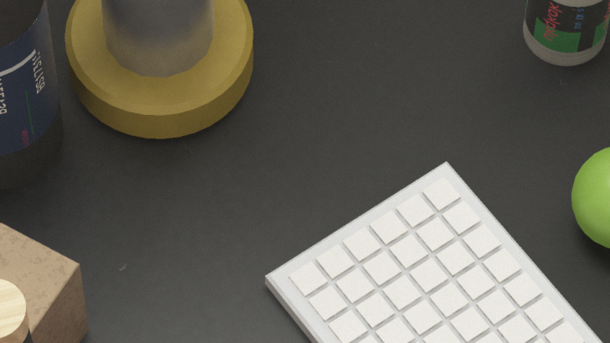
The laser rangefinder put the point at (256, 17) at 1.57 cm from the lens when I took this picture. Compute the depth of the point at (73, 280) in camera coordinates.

about 1.4 metres

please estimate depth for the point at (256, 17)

It looks closer to 1.57 metres, so I'd double-check that 1.57 cm.

